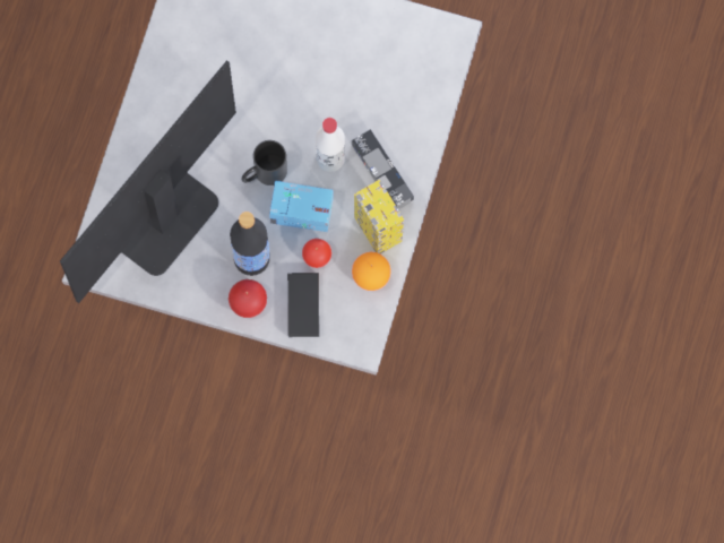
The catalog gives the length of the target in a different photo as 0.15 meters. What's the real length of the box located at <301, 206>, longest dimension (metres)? The overall length of the box located at <301, 206> works out to 0.12 meters.
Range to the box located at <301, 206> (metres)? The range from the camera to the box located at <301, 206> is 5.44 meters.
